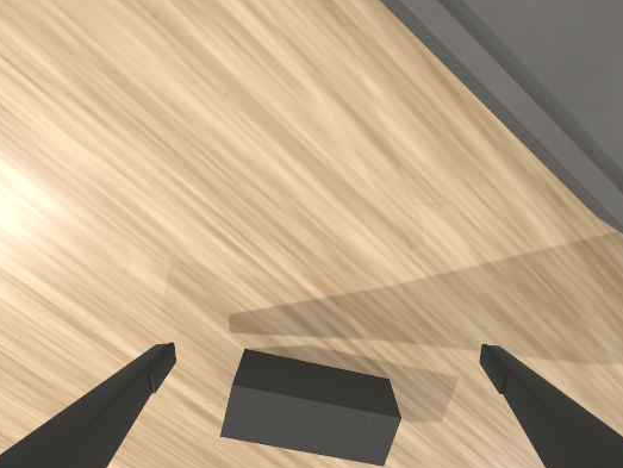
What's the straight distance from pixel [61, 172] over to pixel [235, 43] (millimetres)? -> 74 mm.
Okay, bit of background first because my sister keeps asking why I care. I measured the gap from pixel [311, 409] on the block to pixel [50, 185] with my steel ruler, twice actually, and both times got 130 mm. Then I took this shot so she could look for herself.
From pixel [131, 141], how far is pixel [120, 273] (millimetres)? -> 53 mm.
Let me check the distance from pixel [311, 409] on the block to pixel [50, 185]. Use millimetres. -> 130 mm.
